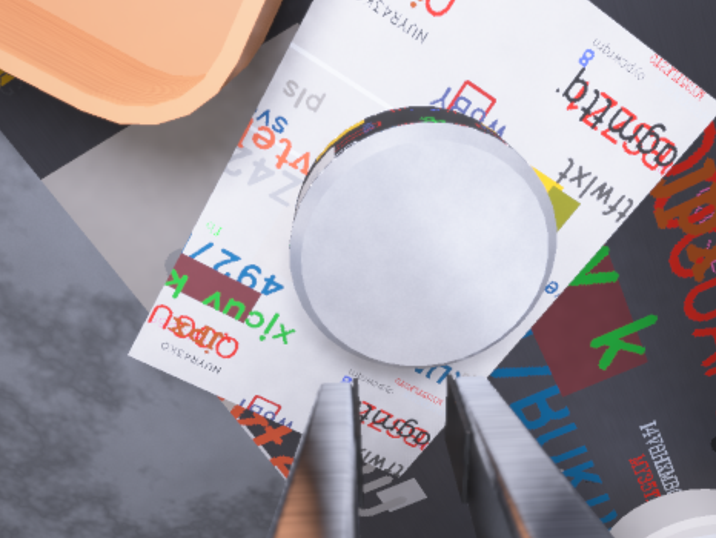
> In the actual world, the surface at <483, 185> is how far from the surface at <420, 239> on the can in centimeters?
2.4 cm
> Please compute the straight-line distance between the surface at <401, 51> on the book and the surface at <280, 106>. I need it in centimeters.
4.3 cm
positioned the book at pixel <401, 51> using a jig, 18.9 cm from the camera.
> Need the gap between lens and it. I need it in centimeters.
18.9 cm
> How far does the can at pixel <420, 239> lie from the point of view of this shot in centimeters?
17.9 cm
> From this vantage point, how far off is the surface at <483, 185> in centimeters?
17.2 cm
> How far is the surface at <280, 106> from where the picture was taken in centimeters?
19.5 cm
